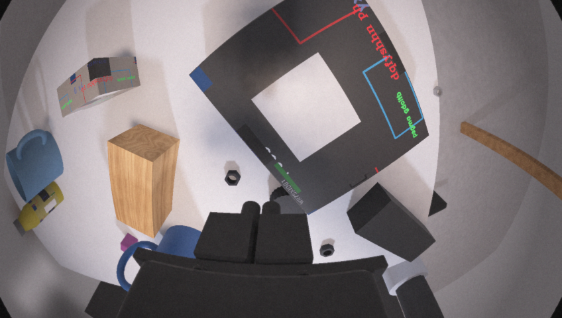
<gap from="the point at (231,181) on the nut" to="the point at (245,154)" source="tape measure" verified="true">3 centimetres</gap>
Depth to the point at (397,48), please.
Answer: 12.6 centimetres
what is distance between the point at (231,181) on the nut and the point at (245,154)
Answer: 3 centimetres
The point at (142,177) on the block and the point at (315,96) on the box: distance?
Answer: 13.6 centimetres
